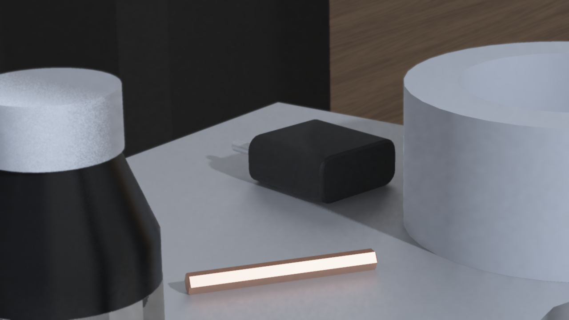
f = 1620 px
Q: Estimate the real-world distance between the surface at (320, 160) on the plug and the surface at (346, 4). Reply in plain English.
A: Somewhere around 404.4cm.
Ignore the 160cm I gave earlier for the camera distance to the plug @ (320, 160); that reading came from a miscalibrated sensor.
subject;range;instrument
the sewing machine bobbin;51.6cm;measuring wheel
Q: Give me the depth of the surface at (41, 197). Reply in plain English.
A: Its depth is about 31.1cm.
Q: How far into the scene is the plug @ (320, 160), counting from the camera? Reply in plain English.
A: Looks like 55.4cm.
